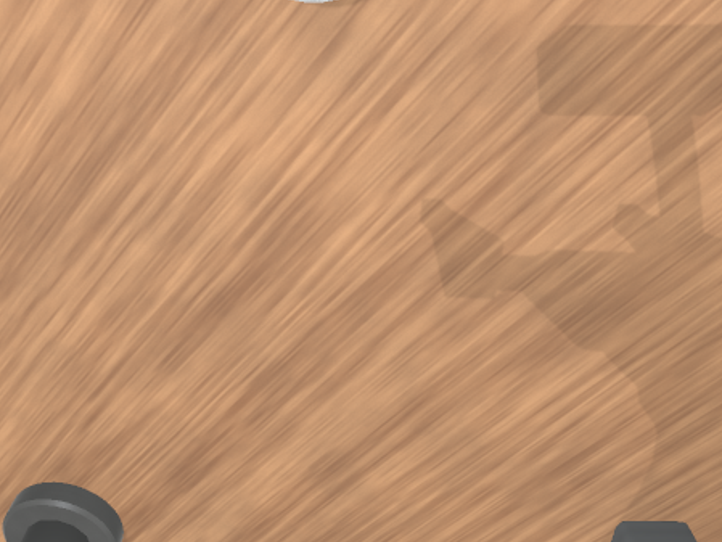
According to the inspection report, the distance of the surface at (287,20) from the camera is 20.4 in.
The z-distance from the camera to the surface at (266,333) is 25.8 in.
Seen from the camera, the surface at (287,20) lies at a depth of 20.4 in.
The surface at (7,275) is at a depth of 25 in.
